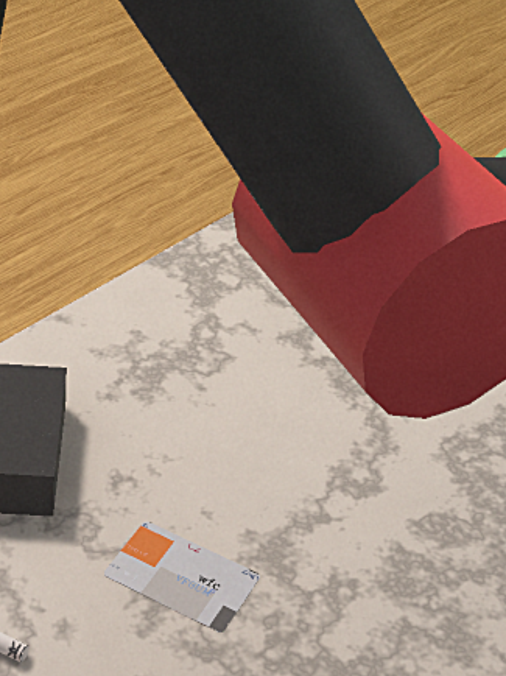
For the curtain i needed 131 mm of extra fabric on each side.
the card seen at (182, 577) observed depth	916 mm.
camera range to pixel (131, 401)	1036 mm.
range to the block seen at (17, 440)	942 mm.
